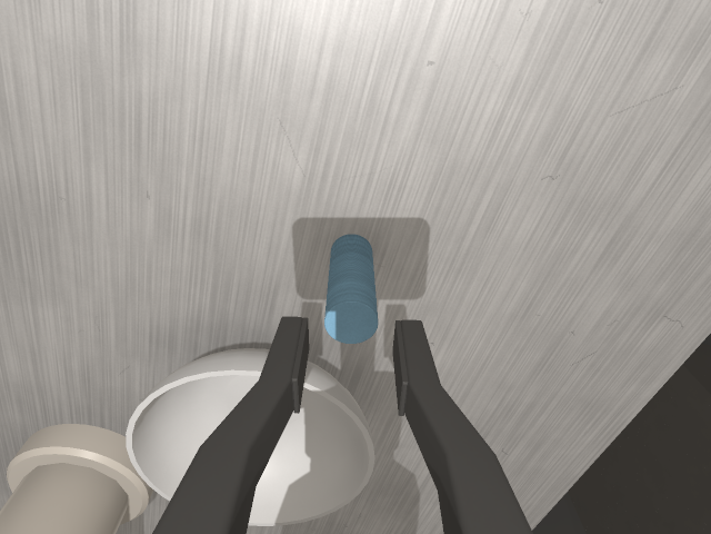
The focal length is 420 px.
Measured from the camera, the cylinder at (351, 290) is 16.3 cm away.
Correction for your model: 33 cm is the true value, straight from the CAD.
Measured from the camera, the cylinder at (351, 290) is 33 cm away.
